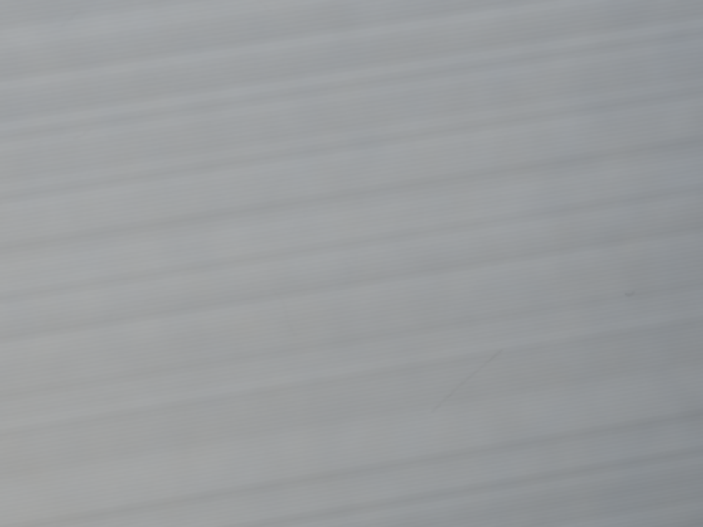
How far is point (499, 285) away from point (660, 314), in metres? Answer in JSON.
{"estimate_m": 0.021}
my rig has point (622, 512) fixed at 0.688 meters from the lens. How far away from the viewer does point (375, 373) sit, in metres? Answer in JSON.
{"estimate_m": 0.668}
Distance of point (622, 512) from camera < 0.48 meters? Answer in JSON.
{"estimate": false}
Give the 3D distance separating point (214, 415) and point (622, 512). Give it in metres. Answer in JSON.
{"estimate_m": 0.053}
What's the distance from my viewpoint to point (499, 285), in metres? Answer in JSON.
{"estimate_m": 0.668}
